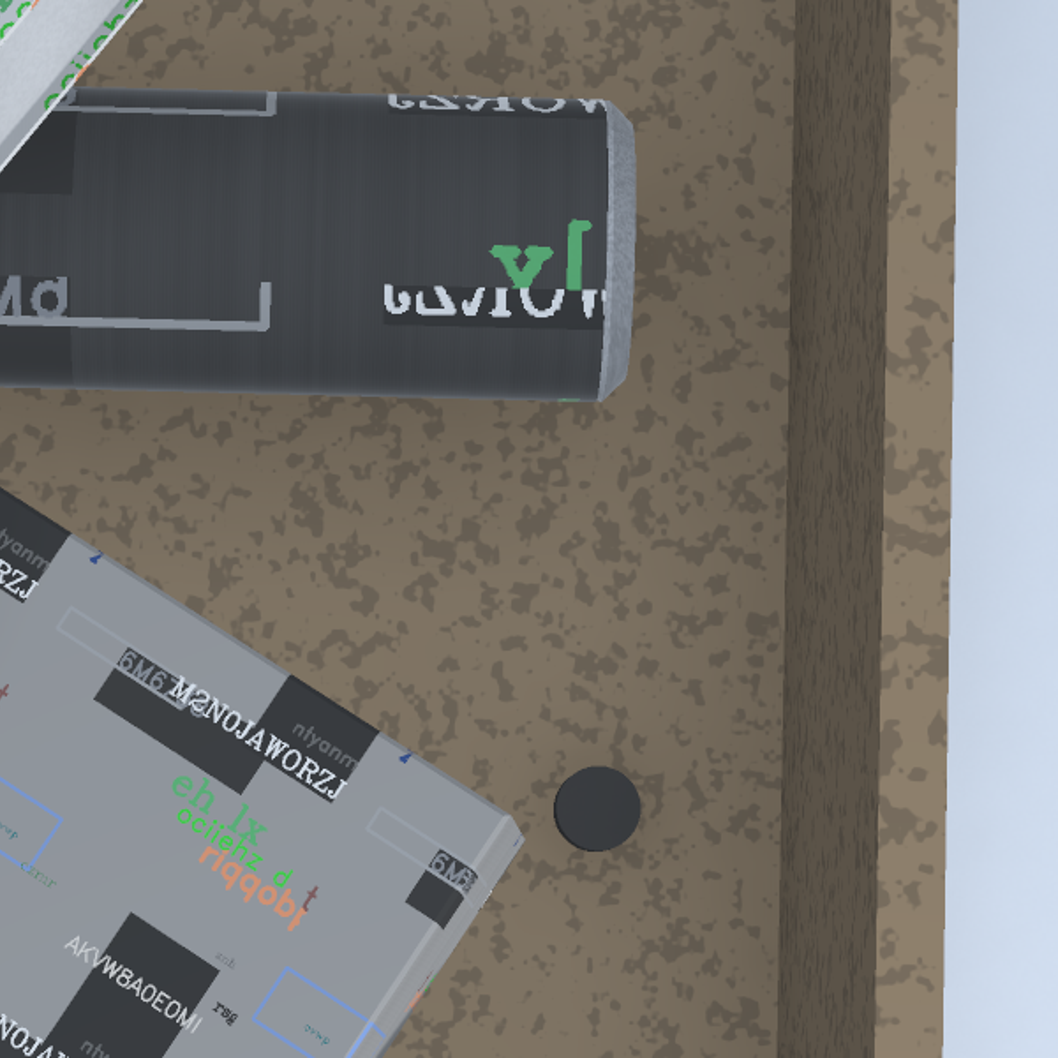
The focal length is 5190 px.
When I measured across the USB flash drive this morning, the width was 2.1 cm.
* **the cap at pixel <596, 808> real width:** 1.5 cm.
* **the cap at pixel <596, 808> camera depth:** 91.8 cm.
